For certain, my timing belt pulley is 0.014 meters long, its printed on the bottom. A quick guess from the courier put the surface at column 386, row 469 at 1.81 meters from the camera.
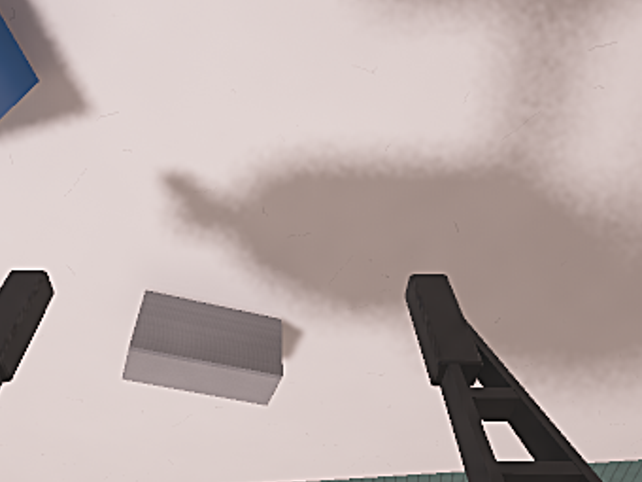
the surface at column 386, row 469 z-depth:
0.34 meters
